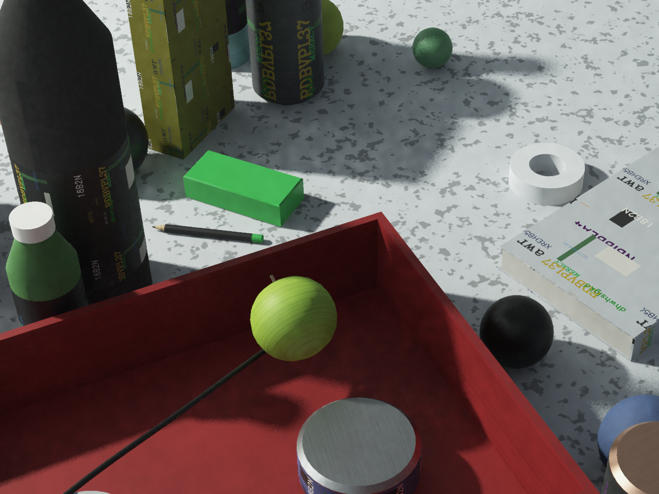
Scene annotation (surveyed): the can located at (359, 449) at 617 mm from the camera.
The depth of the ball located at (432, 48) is 893 mm.
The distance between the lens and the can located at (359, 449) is 617 mm.
